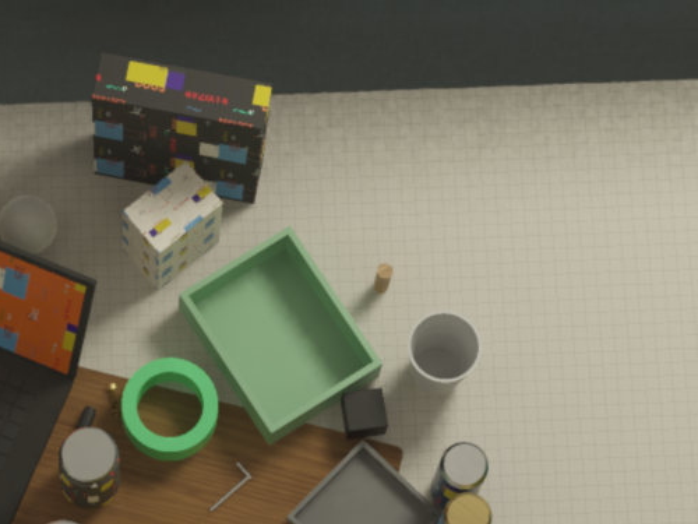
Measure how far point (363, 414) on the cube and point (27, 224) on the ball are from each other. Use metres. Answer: 0.44 m.
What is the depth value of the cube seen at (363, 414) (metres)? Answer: 3.85 m.
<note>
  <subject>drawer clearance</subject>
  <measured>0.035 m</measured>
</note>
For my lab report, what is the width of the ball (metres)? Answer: 0.06 m.
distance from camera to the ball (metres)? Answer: 3.88 m.
